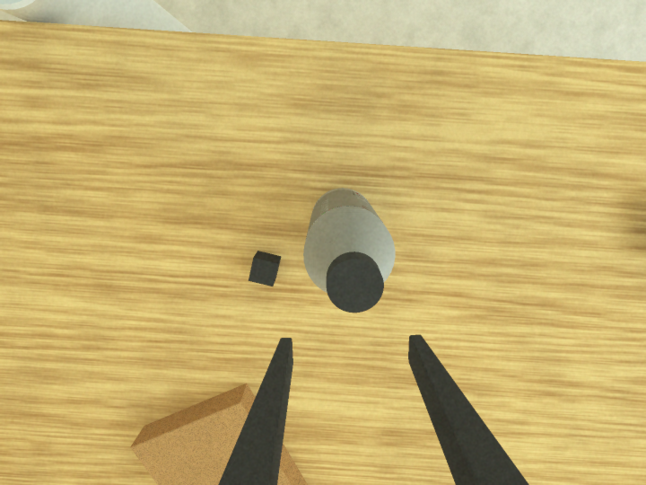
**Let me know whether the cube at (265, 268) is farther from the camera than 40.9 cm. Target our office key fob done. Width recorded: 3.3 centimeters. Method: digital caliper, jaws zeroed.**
No.

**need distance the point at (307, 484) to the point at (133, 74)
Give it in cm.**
About 48.2 cm.

